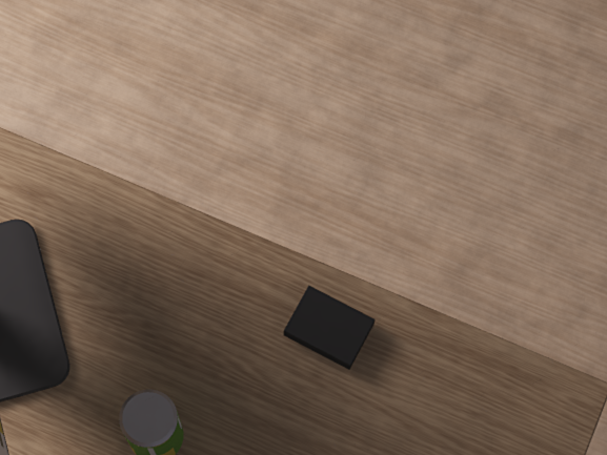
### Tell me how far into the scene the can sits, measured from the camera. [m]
1.73

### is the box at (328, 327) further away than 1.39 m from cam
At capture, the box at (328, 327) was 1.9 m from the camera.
Yep.

